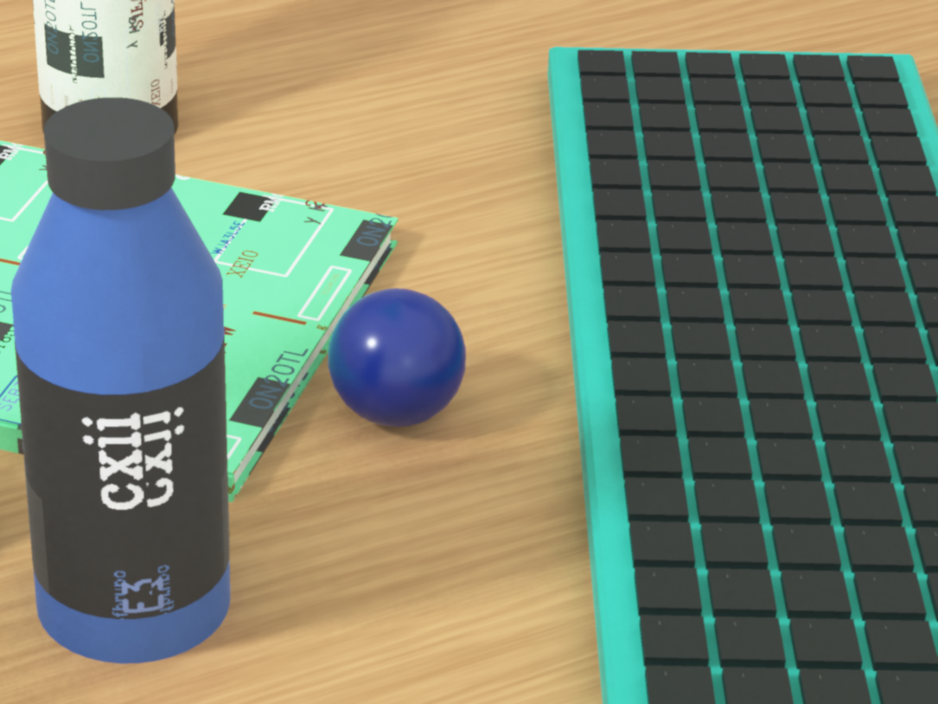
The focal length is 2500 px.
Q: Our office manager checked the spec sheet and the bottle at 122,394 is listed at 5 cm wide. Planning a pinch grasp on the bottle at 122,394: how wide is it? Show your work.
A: Physical size ≈ 5.0 cm (given)
Answer: 5.0 cm
